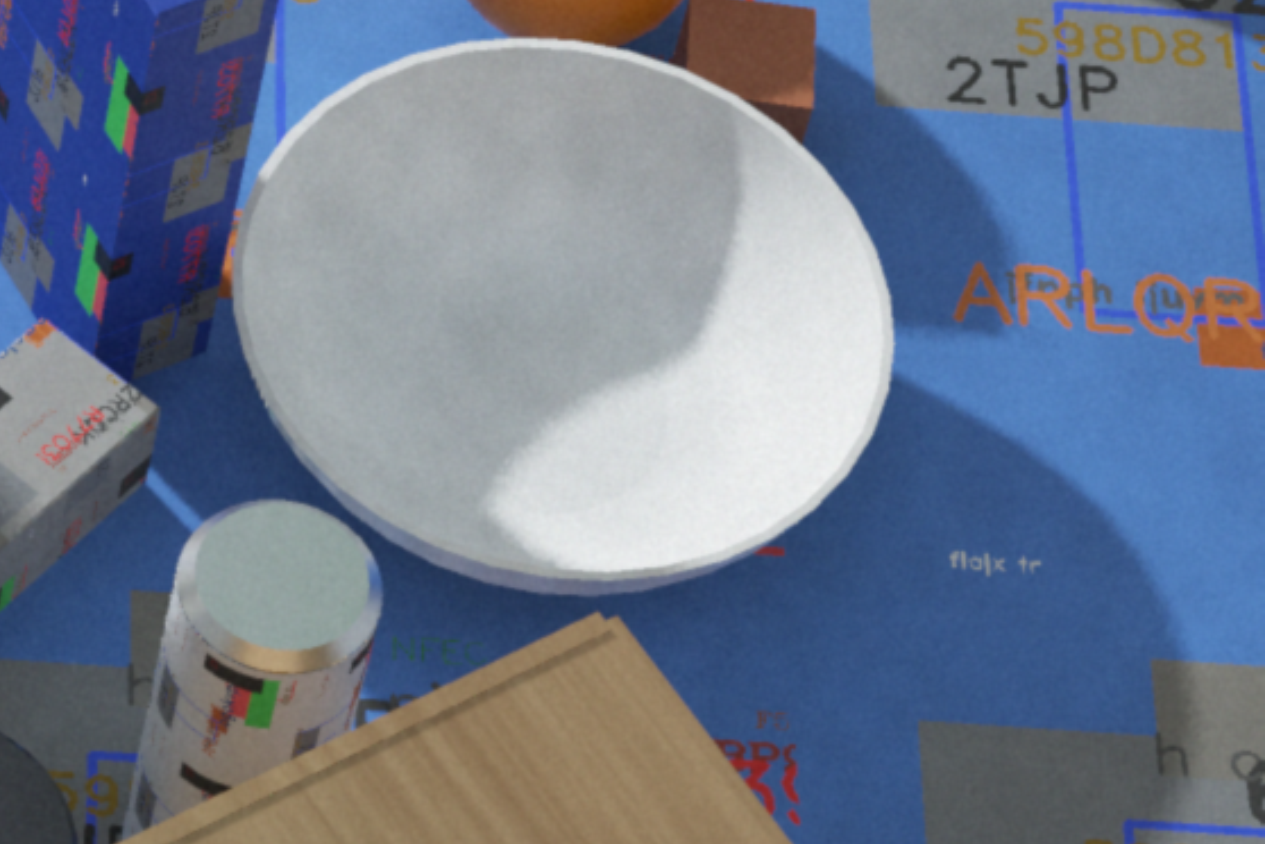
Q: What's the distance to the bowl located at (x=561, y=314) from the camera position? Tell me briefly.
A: Somewhere near 2.2 m.
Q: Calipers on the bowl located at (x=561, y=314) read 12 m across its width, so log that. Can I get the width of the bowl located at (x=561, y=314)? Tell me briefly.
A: It looks closer to 0.18 m, so I'd double-check that 12 m.
